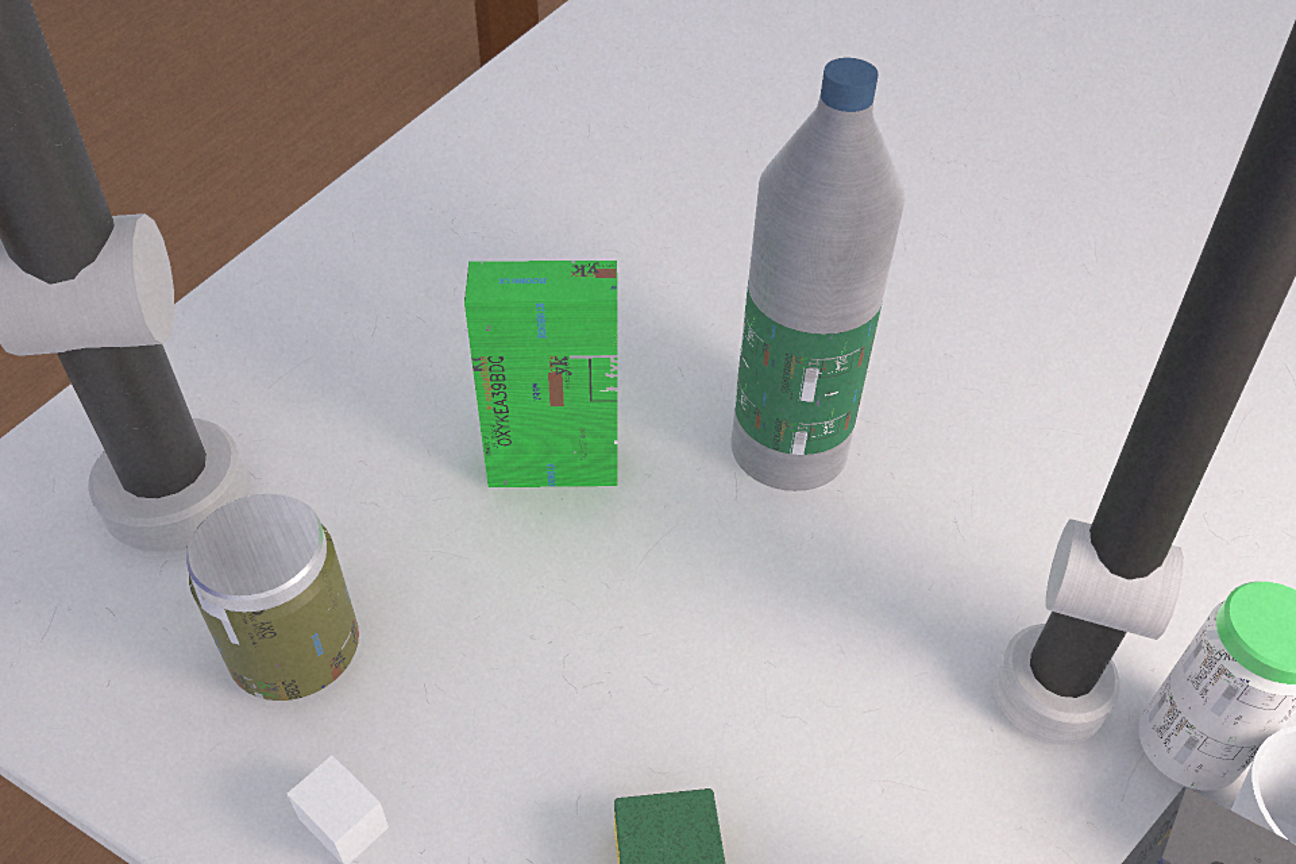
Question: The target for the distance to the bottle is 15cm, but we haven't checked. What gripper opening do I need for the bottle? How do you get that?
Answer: Distance ≈ 71.7 cm
Endpoints: (751, 259), (884, 288)
Apparent size = √((884 − 751)² + (288 − 259)²) = 136 px
Focal length ≈ 1160 px
Actual size = distance × apparent size / focal length = 71.7 × 136 / 1160 = 8.4 cm
